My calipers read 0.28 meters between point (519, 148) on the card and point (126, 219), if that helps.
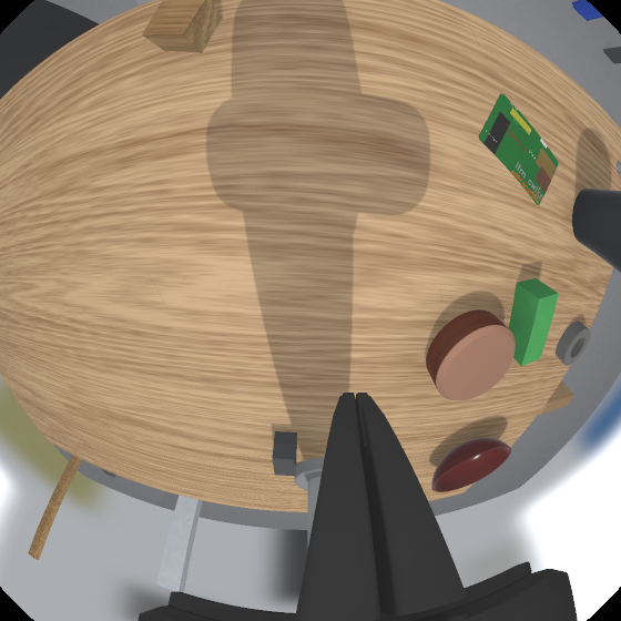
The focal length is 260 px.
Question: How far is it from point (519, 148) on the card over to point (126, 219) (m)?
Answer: 0.28

